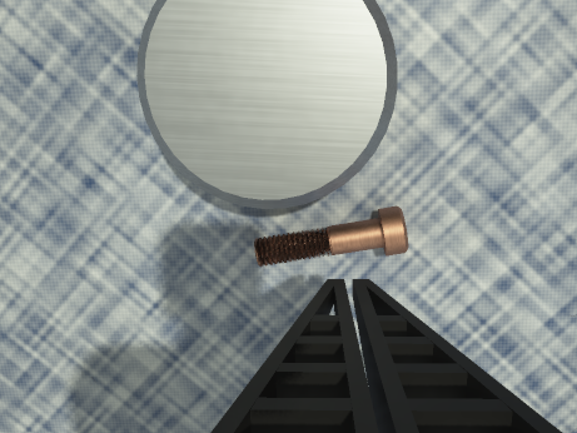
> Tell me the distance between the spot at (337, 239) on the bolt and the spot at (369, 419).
4.8 inches
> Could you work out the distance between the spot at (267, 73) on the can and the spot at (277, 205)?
1.7 inches
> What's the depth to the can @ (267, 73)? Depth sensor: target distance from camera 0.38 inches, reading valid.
It looks closer to 6.1 inches, so I'd double-check that 0.38 inches.
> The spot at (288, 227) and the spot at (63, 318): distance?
4.2 inches
